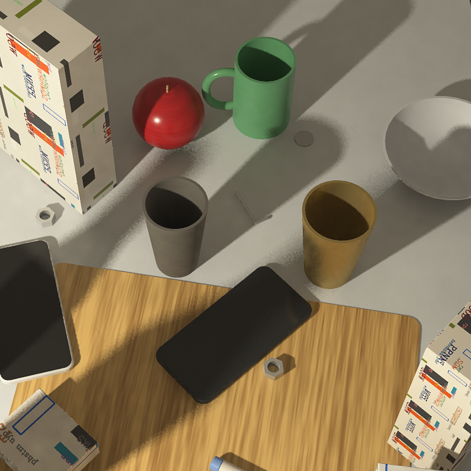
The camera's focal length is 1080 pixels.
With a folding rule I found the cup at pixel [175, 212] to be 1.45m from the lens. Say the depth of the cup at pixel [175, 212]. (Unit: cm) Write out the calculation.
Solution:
Distance from the camera = 145.0 cm (given)
There's nothing to calculate: the depth is 145.0 cm.
